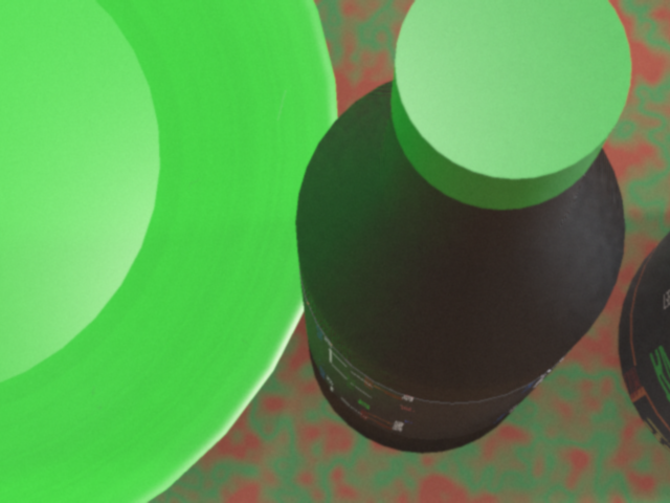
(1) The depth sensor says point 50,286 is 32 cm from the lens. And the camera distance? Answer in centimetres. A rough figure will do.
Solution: 32
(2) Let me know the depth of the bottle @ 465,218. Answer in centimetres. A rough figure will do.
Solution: 17
